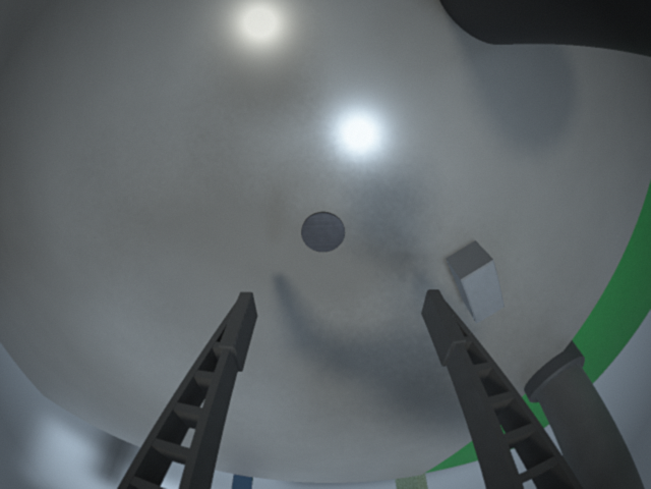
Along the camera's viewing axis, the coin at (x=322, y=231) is 129 mm out.
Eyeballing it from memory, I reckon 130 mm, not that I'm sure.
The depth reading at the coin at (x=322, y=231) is 129 mm.
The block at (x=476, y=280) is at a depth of 120 mm.
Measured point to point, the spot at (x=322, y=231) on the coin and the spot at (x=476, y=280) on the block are 82 mm apart.
